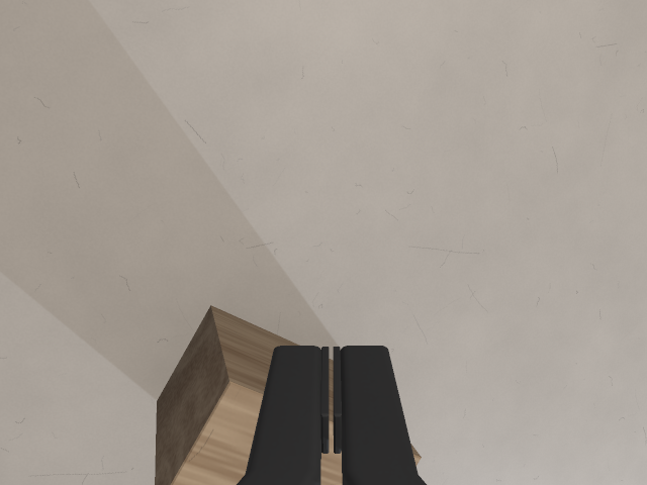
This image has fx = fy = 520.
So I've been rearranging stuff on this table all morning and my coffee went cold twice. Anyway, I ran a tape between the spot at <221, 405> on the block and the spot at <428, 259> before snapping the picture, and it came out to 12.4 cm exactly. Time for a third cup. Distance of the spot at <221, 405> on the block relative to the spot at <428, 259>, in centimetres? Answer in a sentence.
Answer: Going straight from the spot at <221, 405> on the block to the spot at <428, 259> covers 12.4 cm.
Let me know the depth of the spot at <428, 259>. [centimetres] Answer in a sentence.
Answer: Measured from the camera, the spot at <428, 259> is 24.3 cm away.
